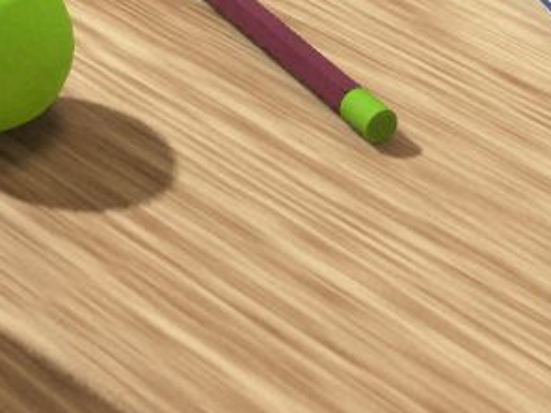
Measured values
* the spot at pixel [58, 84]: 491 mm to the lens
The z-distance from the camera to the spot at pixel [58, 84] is 491 mm.
